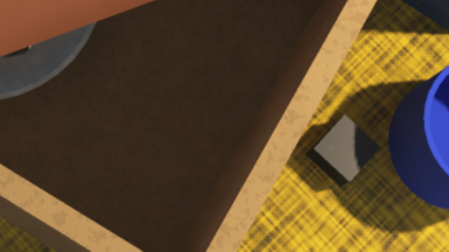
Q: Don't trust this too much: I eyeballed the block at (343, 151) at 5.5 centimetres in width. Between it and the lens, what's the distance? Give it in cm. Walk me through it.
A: Real size ≈ 2.7 cm
Opposite edges: (324, 133), (361, 167)
Size in pixels = sqrt((361 - 324)^2 + (167 - 133)^2) = 50 px
Focal length ≈ 1220 px
Depth = focal length * real size / size in pixels = 1220 * 2.7 / 50 = 65.9 cm
